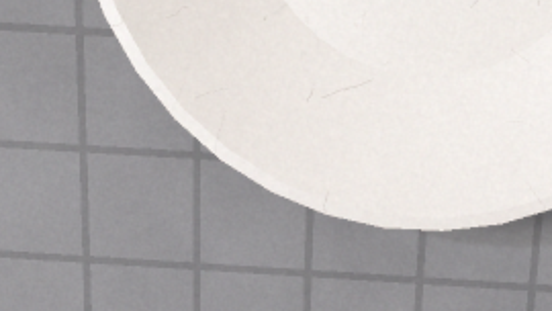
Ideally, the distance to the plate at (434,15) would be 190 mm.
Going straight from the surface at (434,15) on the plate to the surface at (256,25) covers 42 mm.
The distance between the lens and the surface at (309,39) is 203 mm.
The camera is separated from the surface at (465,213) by 184 mm.
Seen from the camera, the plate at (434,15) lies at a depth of 198 mm.
